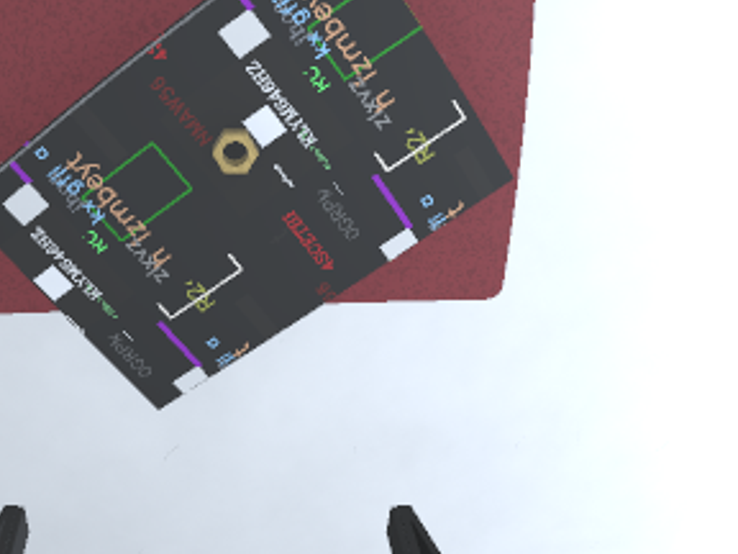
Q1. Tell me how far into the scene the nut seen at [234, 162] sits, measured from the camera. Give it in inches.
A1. 14.8 inches

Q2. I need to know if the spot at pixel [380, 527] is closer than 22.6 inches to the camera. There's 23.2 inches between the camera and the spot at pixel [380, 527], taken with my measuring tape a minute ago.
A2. no

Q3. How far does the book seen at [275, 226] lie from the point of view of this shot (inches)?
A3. 16.5 inches

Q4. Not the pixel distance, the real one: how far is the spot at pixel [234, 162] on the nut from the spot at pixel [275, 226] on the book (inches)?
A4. 1.8 inches

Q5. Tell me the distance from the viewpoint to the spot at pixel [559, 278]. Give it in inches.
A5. 20.2 inches

